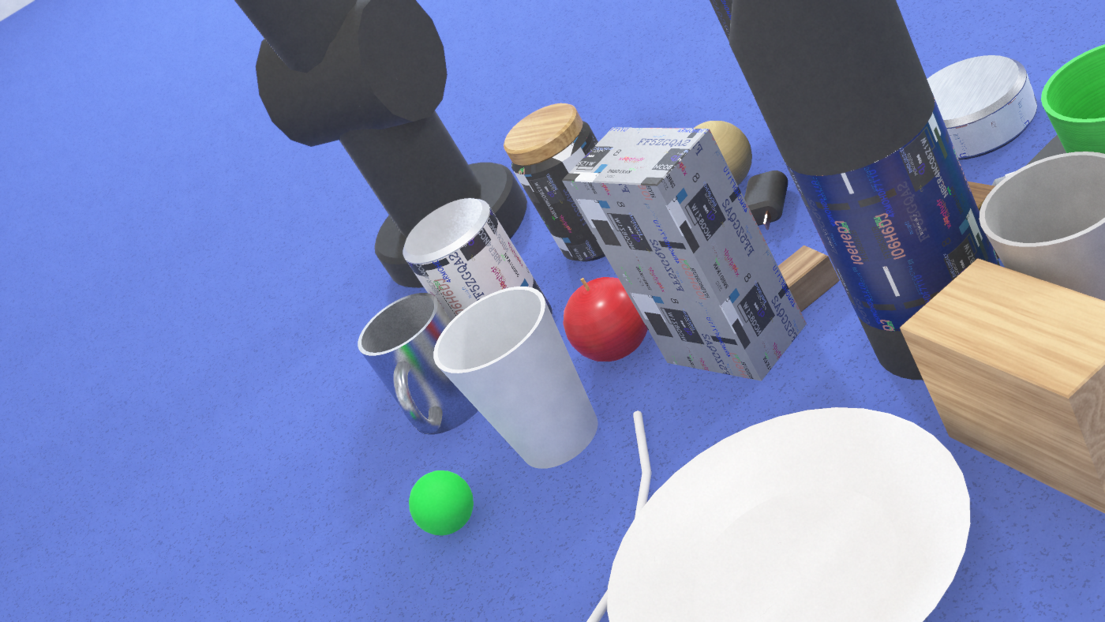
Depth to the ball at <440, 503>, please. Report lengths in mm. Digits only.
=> 906
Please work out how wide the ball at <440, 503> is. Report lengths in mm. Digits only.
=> 42
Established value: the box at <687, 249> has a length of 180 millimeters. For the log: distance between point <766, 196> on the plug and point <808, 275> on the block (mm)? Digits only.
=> 117
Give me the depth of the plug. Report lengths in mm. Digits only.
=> 1011
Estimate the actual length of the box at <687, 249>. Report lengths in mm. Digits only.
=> 180
